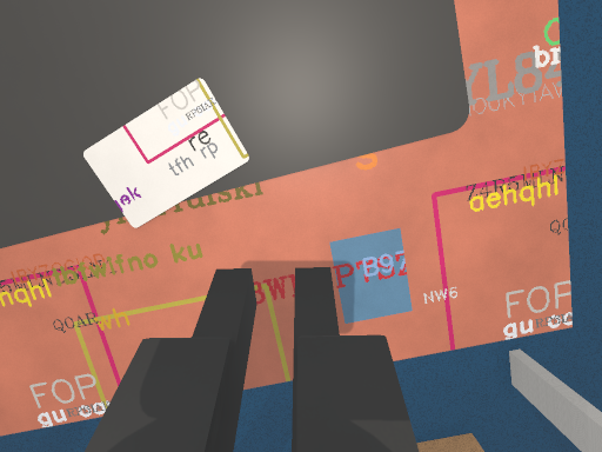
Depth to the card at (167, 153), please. 17cm
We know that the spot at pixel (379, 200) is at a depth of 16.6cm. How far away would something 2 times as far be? 33.2cm
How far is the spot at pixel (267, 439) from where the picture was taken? 122.3cm
